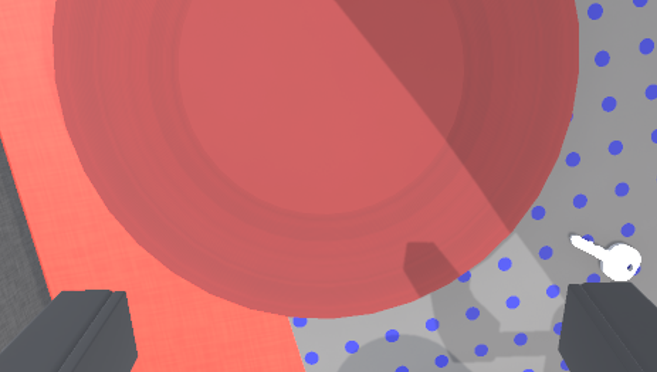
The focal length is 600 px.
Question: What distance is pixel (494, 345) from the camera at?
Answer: roughly 33.4 cm

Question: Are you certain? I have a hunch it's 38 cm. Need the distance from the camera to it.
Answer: roughly 33.4 cm

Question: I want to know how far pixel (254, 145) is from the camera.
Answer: roughly 30.7 cm

